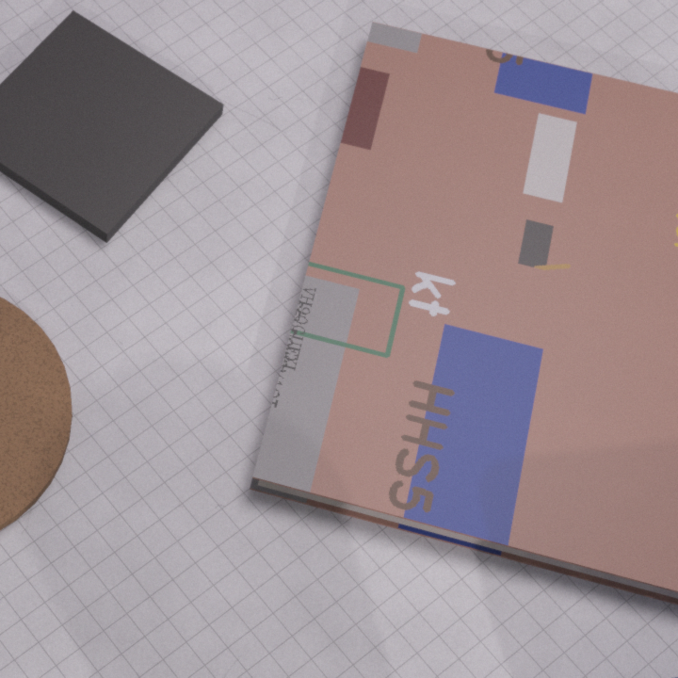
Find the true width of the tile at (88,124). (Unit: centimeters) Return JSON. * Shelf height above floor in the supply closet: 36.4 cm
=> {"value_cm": 6.3}
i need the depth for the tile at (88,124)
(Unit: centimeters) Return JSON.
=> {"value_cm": 50.9}
